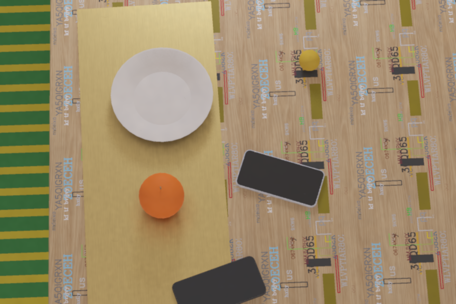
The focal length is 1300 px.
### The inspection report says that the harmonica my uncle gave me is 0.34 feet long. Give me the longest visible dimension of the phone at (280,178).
about 0.5 feet

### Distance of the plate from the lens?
about 8.1 feet

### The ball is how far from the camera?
about 8 feet

